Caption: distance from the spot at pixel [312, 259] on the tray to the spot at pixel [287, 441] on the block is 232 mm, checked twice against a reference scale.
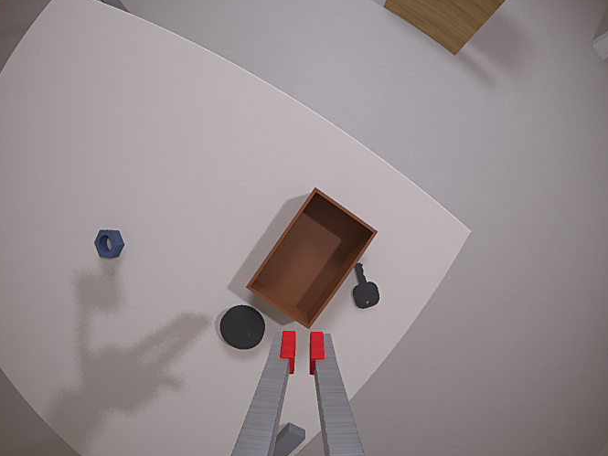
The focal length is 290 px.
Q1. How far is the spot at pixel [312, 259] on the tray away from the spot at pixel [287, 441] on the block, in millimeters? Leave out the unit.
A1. 232

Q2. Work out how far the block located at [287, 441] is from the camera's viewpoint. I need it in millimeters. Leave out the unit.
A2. 284

